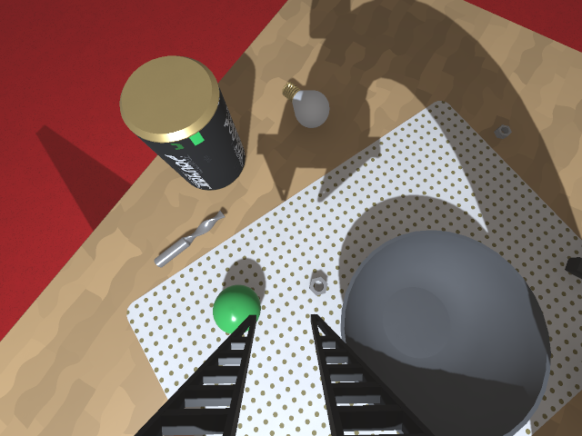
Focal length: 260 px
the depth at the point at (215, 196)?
approx. 28.5 cm
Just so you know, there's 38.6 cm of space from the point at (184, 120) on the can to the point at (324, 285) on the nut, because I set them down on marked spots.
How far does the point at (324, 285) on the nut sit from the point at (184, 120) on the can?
38.6 cm
